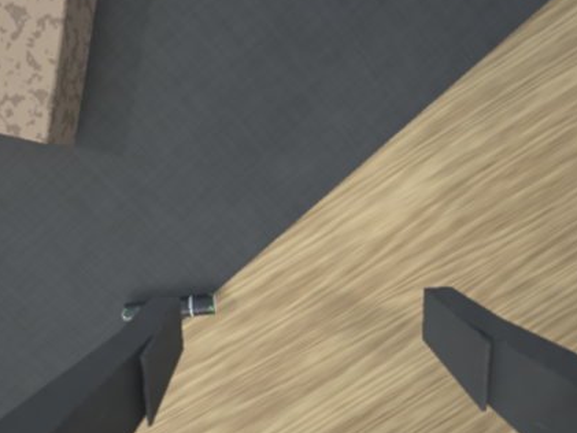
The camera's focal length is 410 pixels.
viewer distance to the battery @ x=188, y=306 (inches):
8
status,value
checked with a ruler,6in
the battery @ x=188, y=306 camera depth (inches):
6
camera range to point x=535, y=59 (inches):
6
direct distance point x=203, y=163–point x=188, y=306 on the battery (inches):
2
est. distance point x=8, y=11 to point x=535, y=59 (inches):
7
